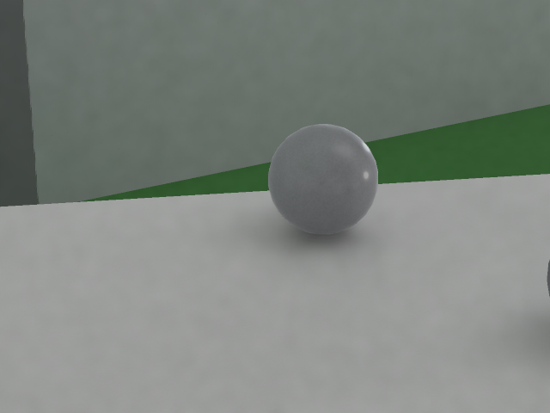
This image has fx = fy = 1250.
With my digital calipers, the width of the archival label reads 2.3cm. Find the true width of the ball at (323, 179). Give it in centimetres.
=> I'd put it at 4.2cm.
